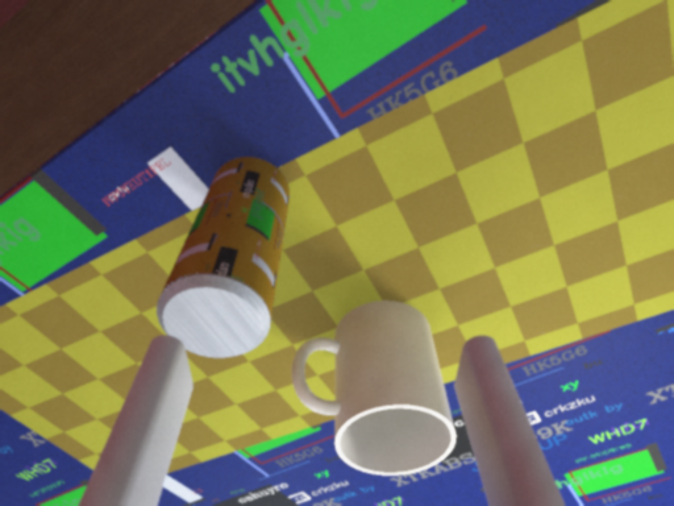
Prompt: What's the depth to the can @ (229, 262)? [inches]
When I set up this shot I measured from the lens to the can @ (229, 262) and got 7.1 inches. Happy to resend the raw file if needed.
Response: 7.1 inches.

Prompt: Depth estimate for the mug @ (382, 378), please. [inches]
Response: 10.7 inches.

